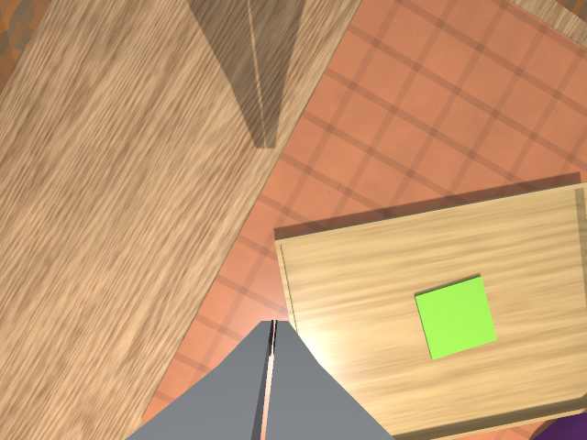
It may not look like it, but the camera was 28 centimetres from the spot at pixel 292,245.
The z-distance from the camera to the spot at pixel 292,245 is 28 centimetres.
